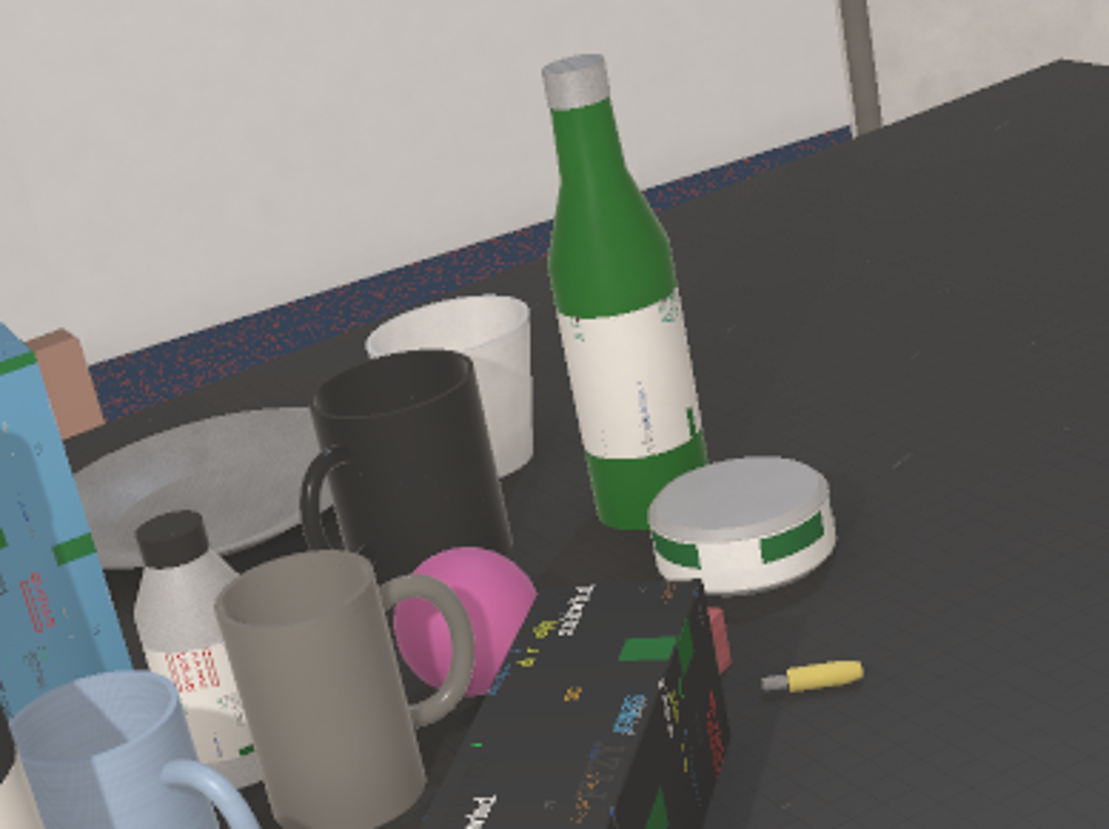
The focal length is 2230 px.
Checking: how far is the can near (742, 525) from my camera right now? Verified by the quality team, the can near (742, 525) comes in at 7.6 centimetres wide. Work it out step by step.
Actual span = 7.6 cm (given)
Endpoints: (653, 544), (832, 508)
Span in pixels = √((832 − 653)² + (544 − 508)²) = 183 px
Depth = focal length × actual span ÷ span in pixels = 2230 × 7.6 ÷ 183 = 92.6 cm
